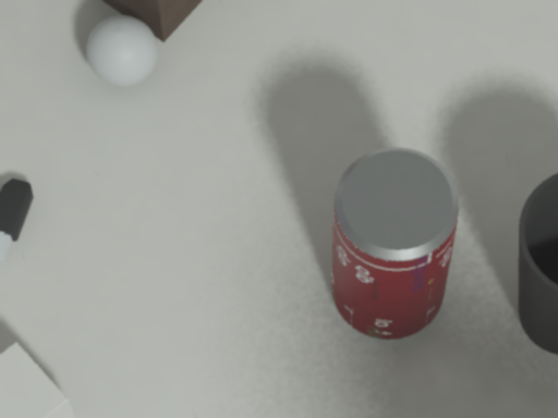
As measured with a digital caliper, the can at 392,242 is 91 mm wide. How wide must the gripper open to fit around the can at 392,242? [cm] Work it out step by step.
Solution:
Real size = 9.1 cm (given)
So the width is 9.1 cm.
